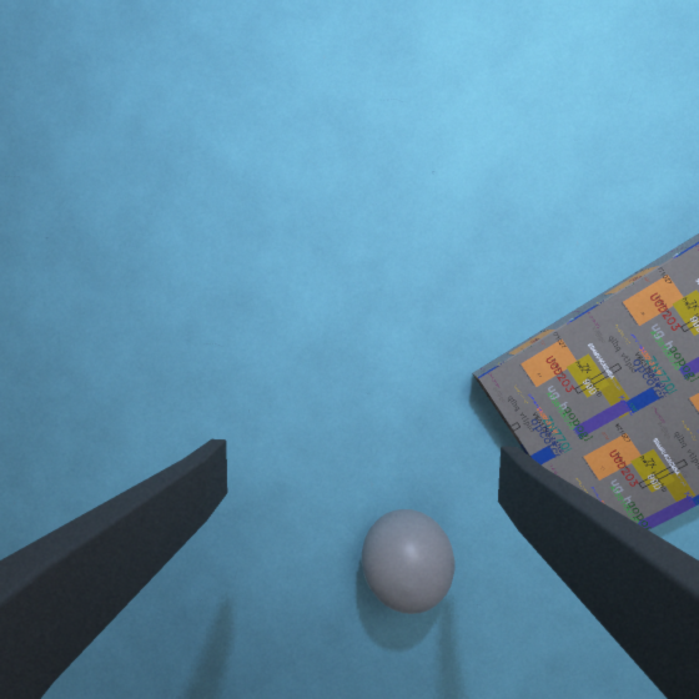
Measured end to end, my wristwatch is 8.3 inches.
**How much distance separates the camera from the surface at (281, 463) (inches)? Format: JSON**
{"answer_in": 11}

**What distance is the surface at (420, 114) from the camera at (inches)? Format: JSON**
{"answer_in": 10}

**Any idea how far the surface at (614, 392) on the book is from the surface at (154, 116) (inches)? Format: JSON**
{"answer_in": 14}

